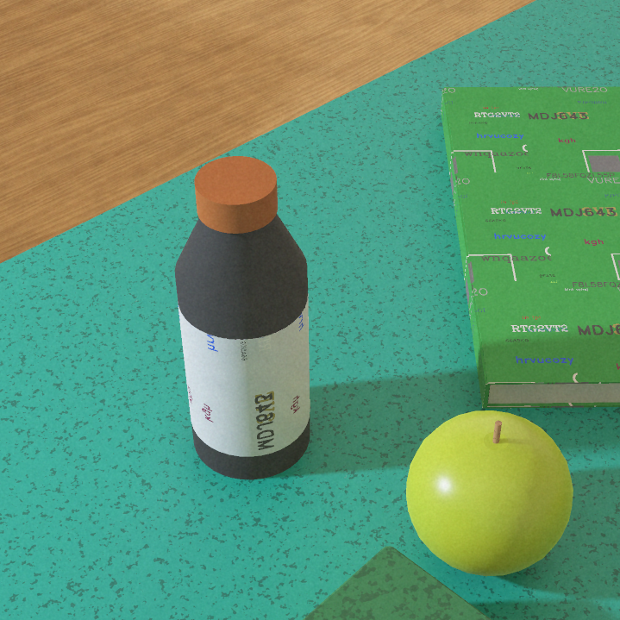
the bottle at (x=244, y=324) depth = 0.468m
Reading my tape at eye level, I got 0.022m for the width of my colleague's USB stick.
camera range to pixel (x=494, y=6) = 2.249m
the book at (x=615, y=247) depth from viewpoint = 0.616m
